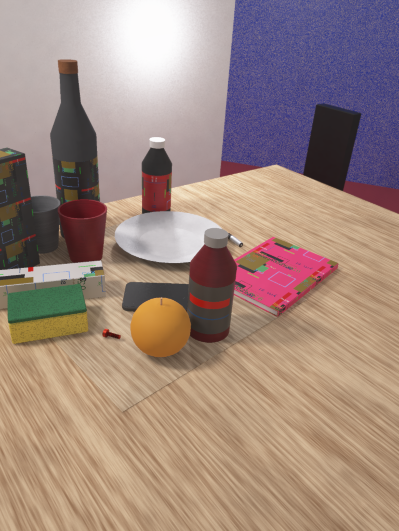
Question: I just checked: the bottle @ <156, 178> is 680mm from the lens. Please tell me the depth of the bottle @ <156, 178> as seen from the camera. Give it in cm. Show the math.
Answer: Distance: about 68.0 cm (your figure)
Answer: 68.0 cm
